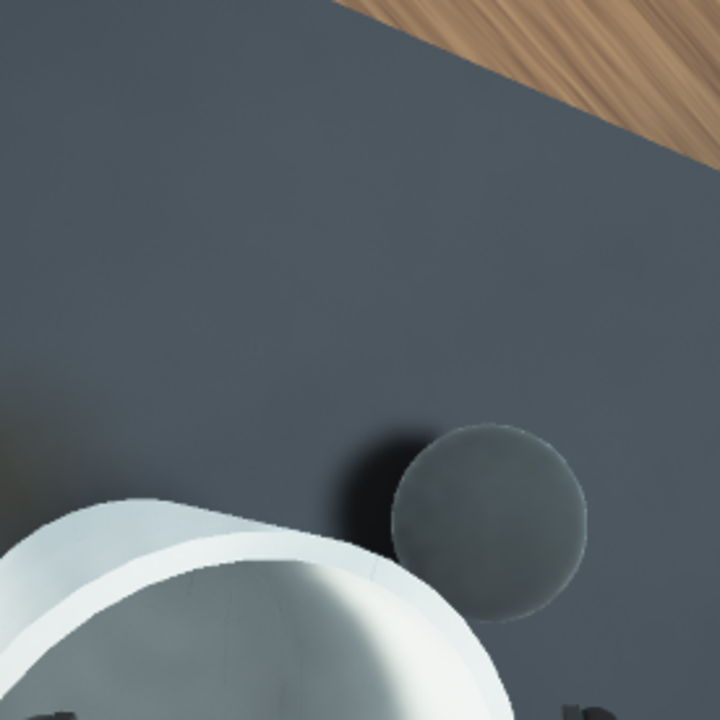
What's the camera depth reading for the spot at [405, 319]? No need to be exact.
Roughly 9 in
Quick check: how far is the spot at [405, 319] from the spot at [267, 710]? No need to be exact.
Roughly 4 in
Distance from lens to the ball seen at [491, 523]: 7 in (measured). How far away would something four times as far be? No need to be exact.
28 in
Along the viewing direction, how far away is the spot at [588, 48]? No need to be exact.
Roughly 10 in
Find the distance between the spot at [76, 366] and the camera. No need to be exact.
Roughly 8 in
